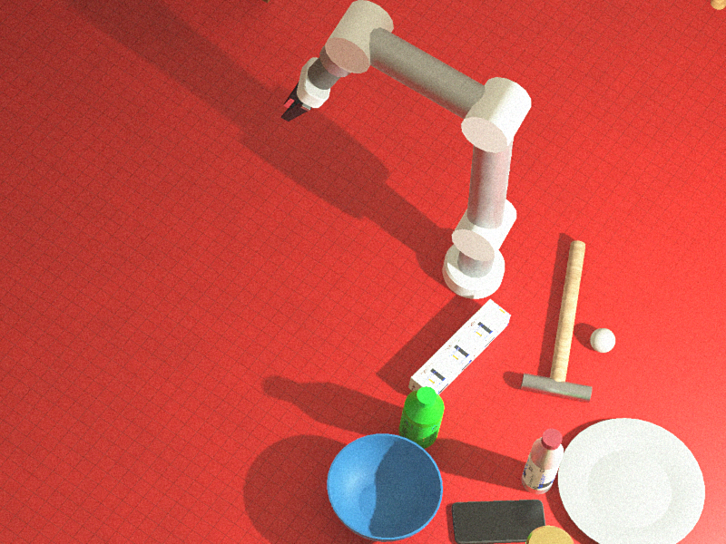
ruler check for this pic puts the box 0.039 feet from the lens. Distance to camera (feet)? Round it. I think there's been a mix-up: it looks like 11 feet, not 0.039 feet.
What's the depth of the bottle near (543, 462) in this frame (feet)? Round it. ~10 feet
